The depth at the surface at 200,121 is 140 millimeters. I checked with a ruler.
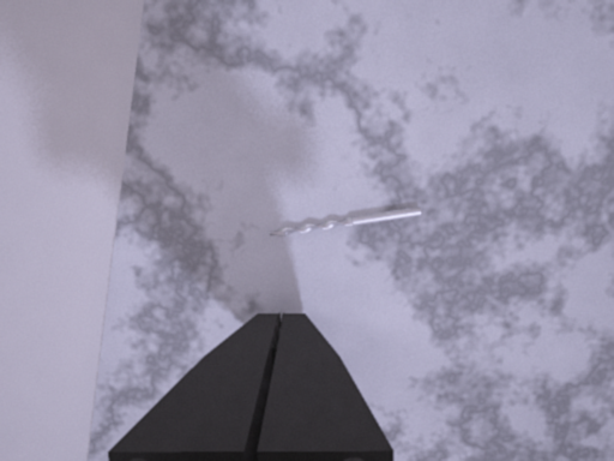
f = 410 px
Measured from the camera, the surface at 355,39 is 133 millimeters away.
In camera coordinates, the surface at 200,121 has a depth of 140 millimeters.
